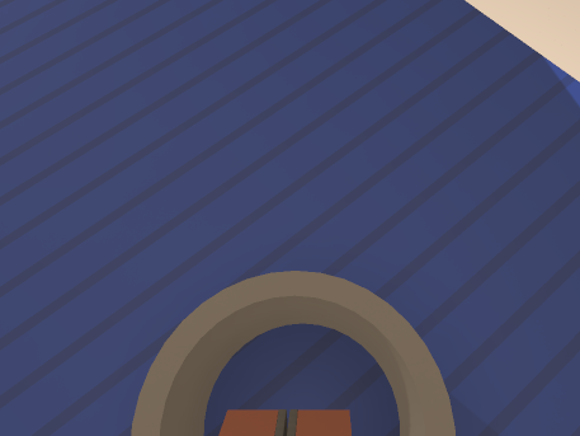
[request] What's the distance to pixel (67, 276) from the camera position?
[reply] approx. 7.9 inches
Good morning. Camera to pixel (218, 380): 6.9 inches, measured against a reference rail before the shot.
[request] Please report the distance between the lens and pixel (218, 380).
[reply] 6.9 inches
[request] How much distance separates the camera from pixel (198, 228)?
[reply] approx. 8 inches
